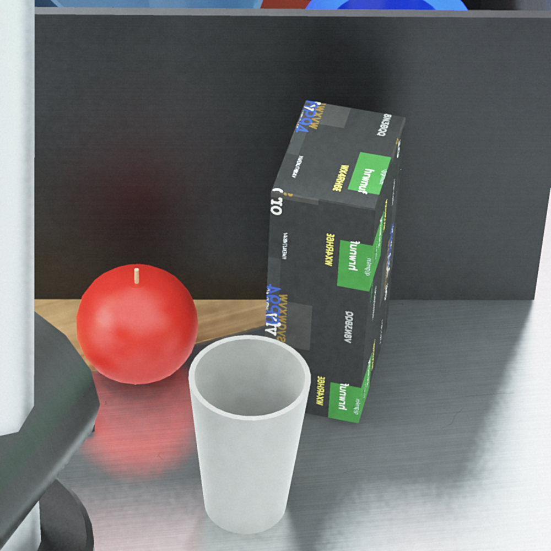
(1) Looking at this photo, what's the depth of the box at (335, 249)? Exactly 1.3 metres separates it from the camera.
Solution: The depth is 1.3 metres.
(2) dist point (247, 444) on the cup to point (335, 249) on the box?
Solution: It comes to 0.13 metres.
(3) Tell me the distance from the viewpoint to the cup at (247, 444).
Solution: The camera is 1.26 metres from the cup at (247, 444).
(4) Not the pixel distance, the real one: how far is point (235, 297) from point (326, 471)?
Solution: Straight line: 0.16 metres.
